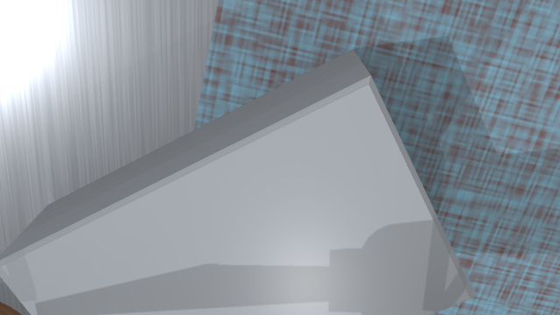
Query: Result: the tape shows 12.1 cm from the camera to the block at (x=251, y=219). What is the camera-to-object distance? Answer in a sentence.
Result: The distance from the camera to the block at (x=251, y=219) is 12.1 cm.
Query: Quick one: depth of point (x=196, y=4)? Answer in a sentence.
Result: The distance from the camera to point (x=196, y=4) is 14.1 cm.
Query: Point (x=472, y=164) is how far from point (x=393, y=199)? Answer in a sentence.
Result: A straight line from point (x=393, y=199) to point (x=472, y=164) would be 4.6 cm long.
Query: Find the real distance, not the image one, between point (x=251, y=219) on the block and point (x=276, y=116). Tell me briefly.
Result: Straight-line distance, point (x=251, y=219) on the block to point (x=276, y=116): 2.3 cm.
